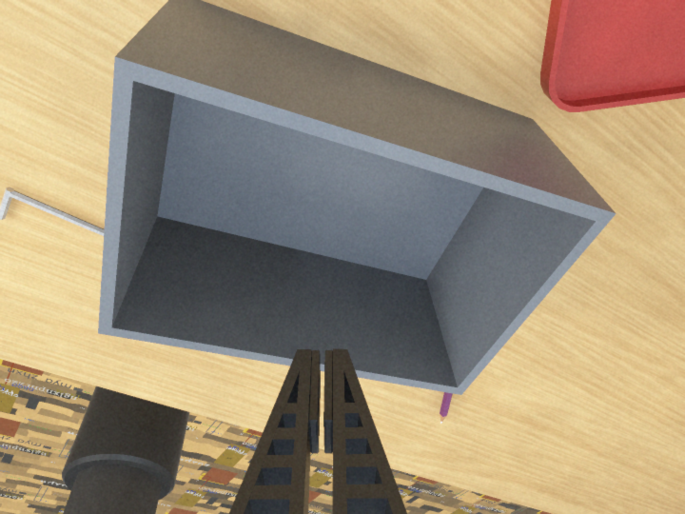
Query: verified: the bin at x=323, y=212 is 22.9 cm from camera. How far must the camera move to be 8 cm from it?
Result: 14.9 cm.
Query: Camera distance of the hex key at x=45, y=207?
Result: Roughly 21.8 cm.
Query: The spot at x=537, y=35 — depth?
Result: Roughly 18.6 cm.
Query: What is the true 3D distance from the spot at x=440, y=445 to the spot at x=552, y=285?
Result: Roughly 25.5 cm.
